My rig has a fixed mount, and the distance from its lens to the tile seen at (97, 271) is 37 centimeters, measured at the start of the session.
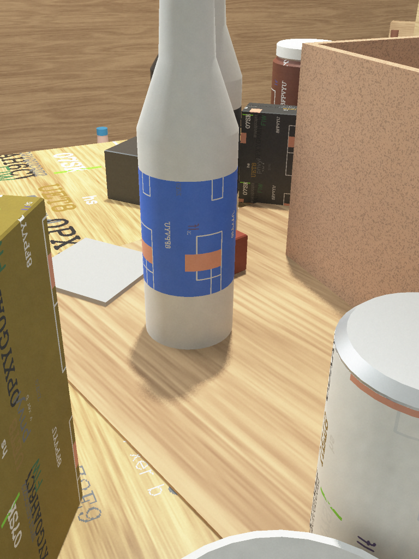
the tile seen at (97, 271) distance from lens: 37 centimeters
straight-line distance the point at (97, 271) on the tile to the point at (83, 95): 191 centimeters
